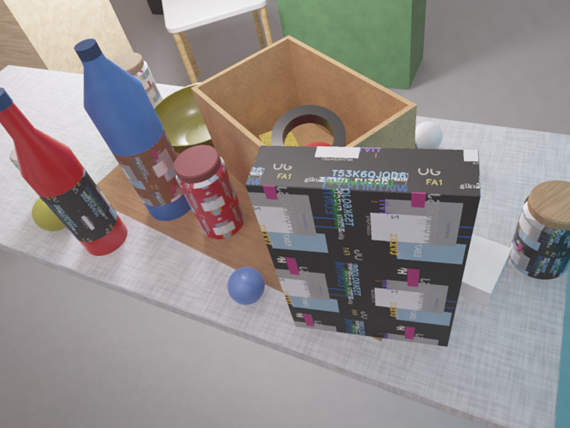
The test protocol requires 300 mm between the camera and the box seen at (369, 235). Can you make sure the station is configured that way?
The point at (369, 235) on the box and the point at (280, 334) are 255 mm apart.
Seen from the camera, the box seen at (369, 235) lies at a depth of 424 mm.
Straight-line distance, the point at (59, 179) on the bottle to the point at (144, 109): 156 mm.
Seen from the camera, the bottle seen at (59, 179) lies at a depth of 642 mm.
